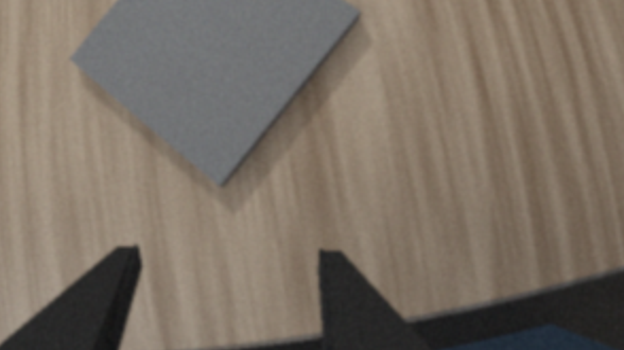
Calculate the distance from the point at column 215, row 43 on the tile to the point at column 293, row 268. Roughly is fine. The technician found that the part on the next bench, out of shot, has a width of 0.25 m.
approx 0.08 m
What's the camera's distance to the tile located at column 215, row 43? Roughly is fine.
The depth is 0.17 m.
